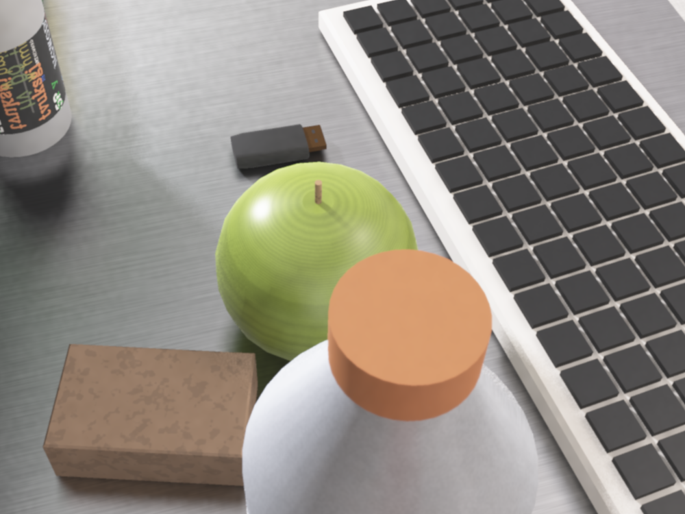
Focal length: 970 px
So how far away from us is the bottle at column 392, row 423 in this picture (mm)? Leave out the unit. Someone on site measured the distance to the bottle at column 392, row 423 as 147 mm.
147
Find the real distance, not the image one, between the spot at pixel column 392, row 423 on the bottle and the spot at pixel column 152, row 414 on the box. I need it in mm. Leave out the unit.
143
